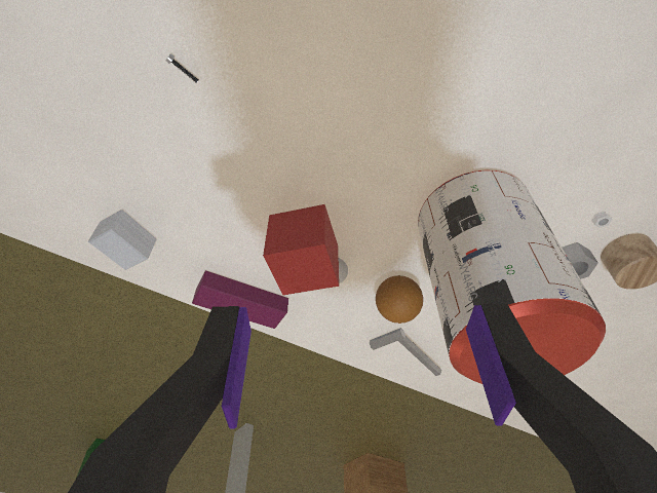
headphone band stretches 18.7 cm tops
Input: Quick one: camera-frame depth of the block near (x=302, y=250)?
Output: approx. 25.6 cm
